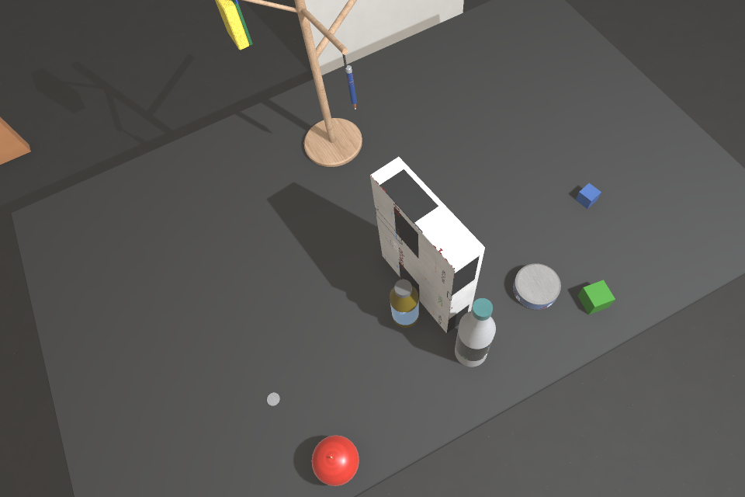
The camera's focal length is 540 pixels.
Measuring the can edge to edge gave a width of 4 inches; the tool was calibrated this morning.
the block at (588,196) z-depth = 54 inches.
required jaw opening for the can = 4 inches.
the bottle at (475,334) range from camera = 42 inches.
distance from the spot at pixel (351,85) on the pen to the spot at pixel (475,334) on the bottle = 22 inches.
